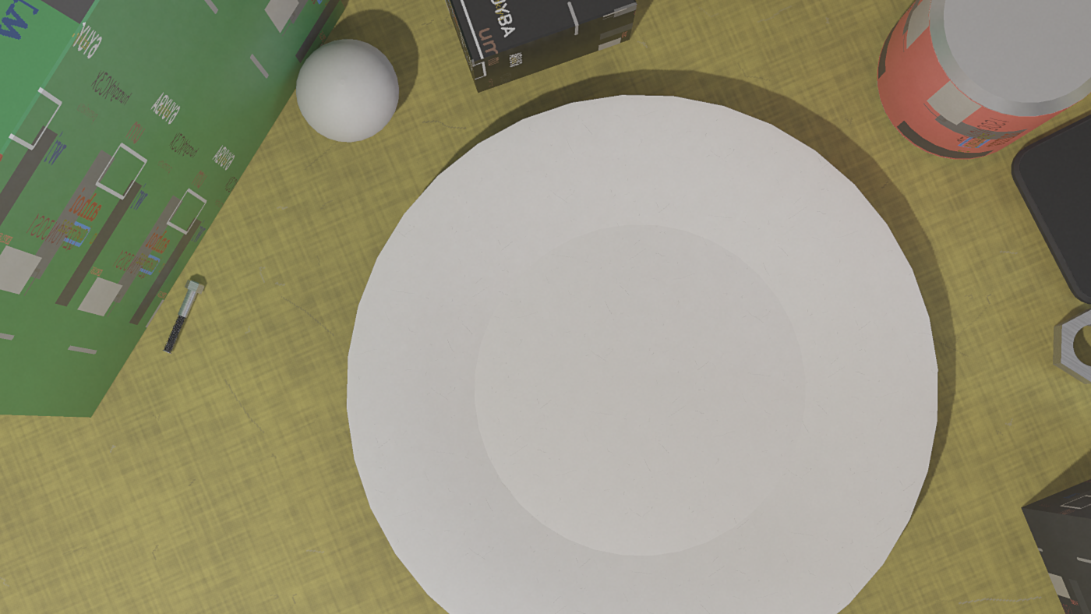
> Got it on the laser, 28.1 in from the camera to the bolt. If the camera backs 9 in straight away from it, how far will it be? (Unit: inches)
37.1 in
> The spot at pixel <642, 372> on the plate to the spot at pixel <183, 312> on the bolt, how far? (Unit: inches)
6.2 in
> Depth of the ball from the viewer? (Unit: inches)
27.1 in
